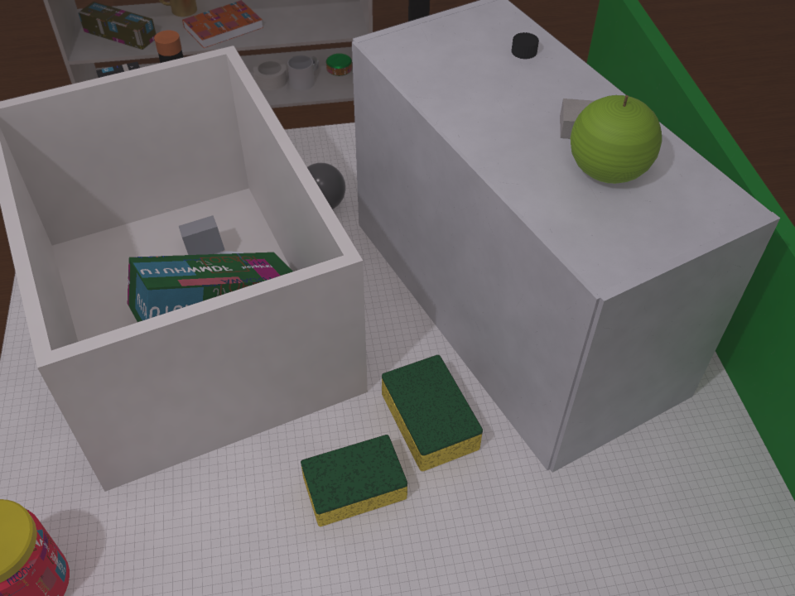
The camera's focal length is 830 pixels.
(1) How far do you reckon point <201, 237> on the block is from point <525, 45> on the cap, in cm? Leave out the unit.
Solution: 45.4
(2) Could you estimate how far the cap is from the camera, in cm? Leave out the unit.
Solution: 88.9
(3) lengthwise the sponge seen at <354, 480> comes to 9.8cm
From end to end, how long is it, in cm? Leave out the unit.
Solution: 9.8
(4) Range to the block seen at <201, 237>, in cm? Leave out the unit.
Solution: 103.8
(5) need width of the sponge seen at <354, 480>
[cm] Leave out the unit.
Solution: 6.9
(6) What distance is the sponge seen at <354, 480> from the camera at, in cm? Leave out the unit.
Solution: 84.1
